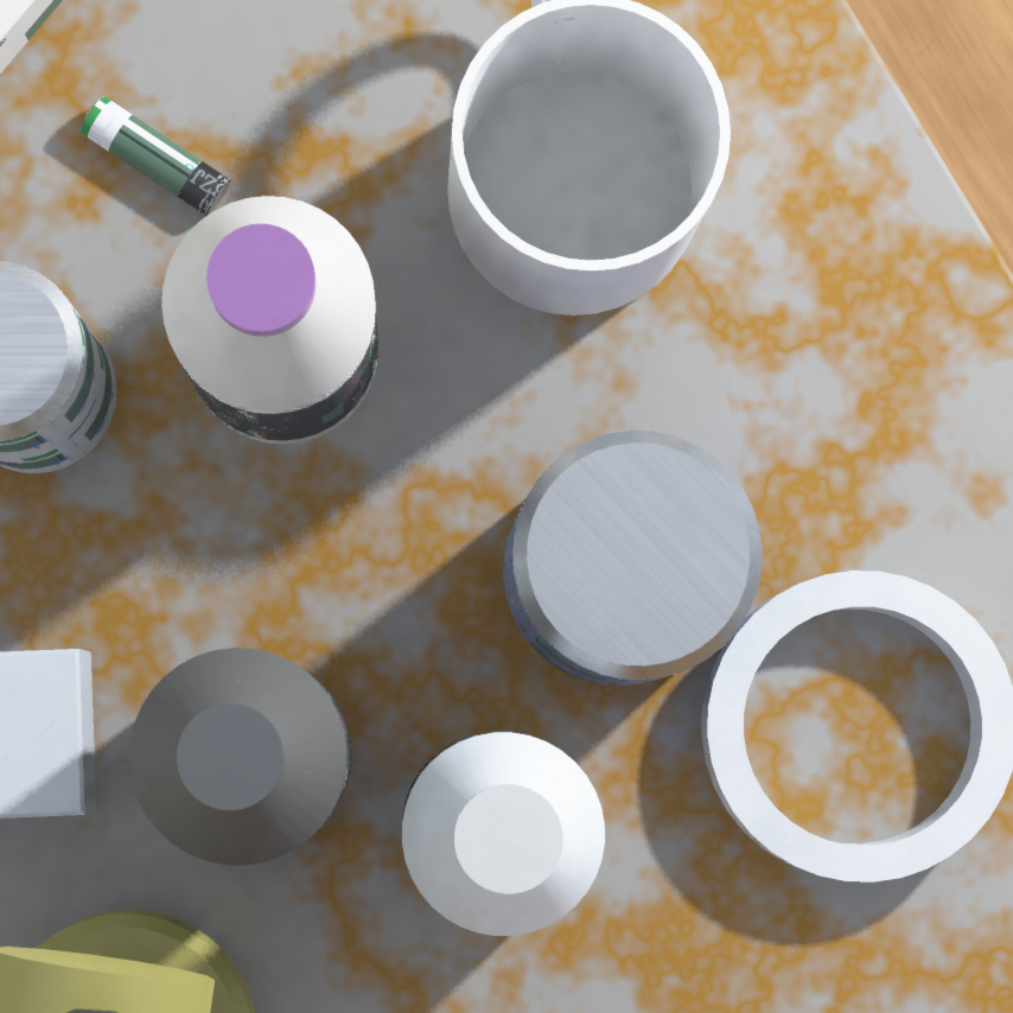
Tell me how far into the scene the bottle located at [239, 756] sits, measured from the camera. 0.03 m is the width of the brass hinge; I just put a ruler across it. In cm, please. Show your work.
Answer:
Real size ~ 6.3 cm
Edges: (157, 685), (319, 827)
Apparent size = sqrt((319 - 157)**2 + (827 - 685)**2) = 215 px
Focal length ~ 3680 px
Depth = focal length * real size / apparent size = 3680 * 6.3 / 215 = 107.8 cm
